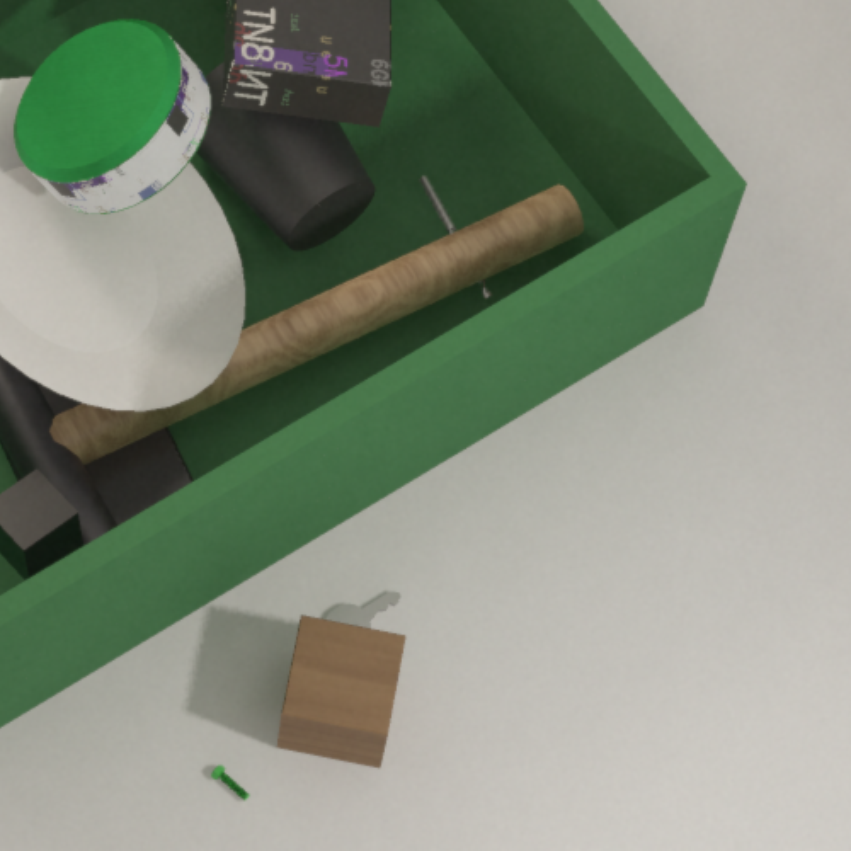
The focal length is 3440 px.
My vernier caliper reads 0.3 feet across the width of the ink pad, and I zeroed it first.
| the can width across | 0.3 feet |
